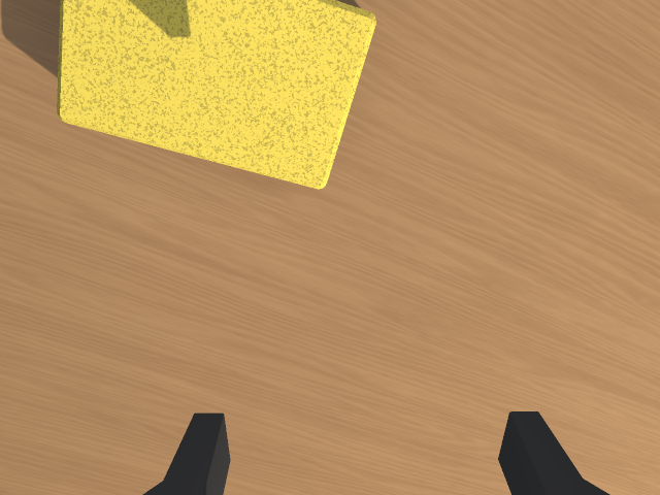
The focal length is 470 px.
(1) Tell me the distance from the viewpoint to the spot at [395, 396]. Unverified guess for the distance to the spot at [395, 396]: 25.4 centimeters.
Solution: 30 centimeters
